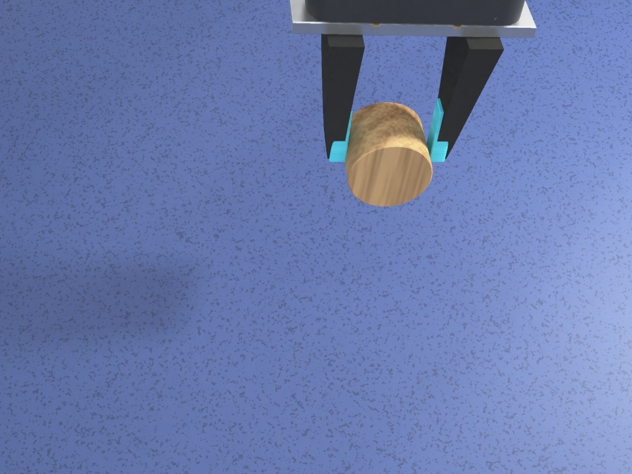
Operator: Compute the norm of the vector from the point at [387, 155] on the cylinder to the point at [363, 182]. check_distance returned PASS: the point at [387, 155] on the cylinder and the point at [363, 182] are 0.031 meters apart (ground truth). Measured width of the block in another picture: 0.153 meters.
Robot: 0.031 meters
